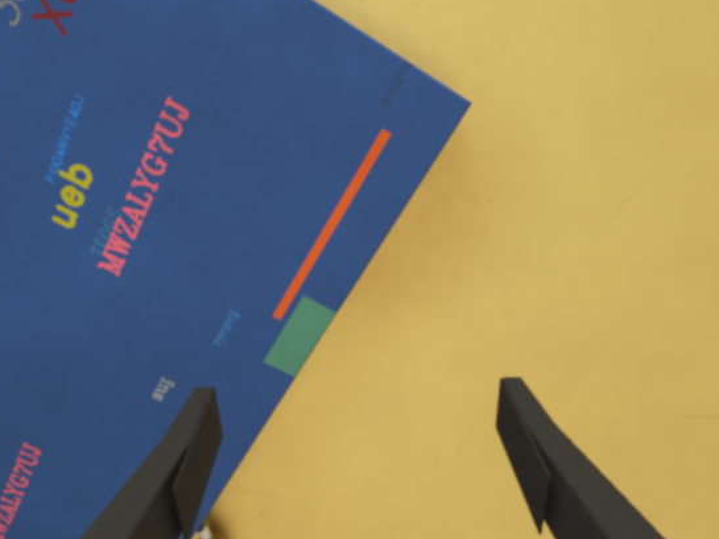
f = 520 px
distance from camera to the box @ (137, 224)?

6.5in

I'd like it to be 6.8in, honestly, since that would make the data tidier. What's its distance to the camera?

6.5in

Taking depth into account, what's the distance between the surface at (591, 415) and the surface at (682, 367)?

1.6in

